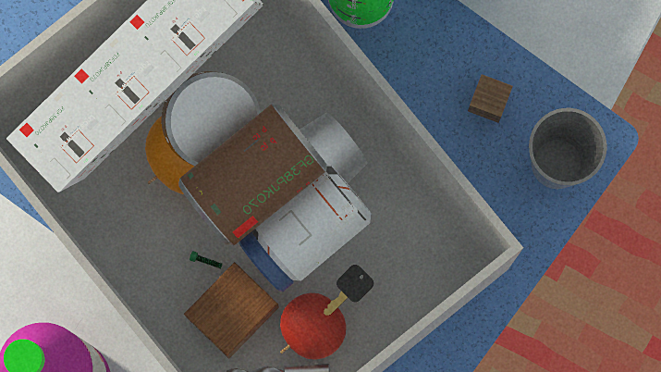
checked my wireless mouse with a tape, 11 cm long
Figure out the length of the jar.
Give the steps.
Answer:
Distance: about 186.5 cm
Edges: (259, 269), (352, 190)
Size in the image = sqrt((352 - 259)^2 + (269 - 190)^2) = 122 px
Focal length: about 2170 px
True size = distance * size in the image / focal length = 186.5 * 122 / 2170 = 10.5 cm
